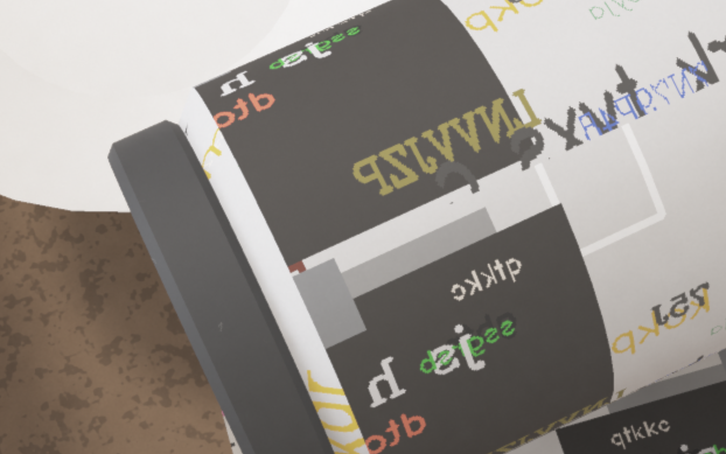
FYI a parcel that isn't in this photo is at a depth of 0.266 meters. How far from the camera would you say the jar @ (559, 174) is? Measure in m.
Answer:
About 0.288 meters.
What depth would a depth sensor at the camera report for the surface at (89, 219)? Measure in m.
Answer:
About 0.468 meters.
